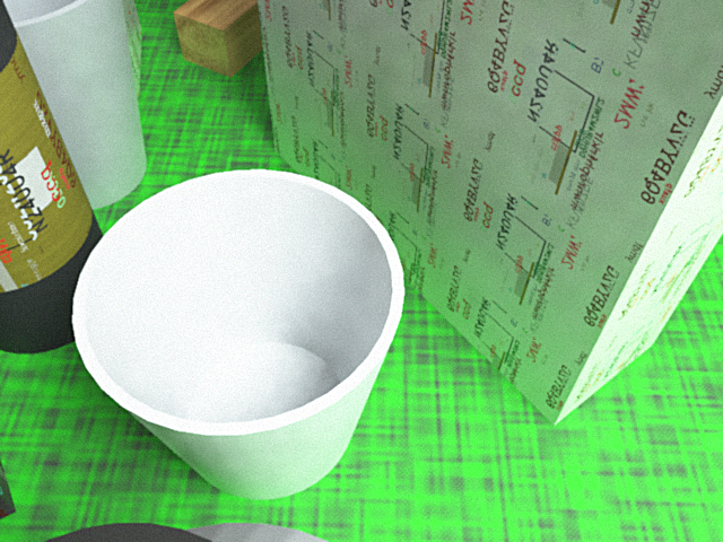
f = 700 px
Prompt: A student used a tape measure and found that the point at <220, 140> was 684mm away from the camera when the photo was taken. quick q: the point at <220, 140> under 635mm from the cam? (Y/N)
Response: N

